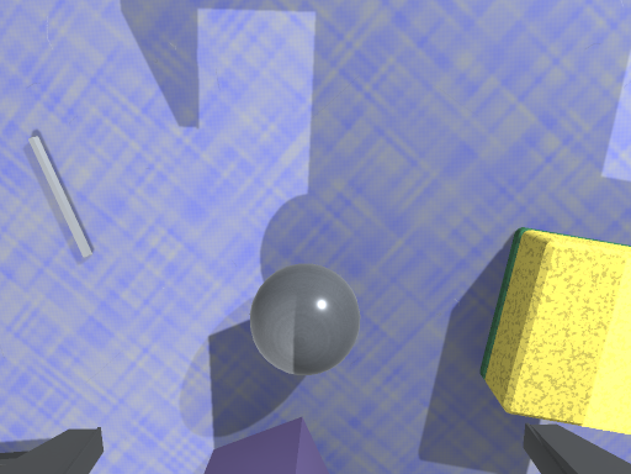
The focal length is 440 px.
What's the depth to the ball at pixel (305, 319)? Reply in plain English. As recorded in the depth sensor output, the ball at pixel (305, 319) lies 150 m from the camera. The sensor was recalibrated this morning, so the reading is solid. Roughly 152 millimeters. The 150 m figure must have the wrong number or unit.
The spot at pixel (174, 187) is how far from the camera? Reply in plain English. Looks like 188 millimeters.
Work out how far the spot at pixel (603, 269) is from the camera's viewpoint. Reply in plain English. The depth is 156 millimeters.
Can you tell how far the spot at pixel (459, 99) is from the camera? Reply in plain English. Maybe 177 millimeters.
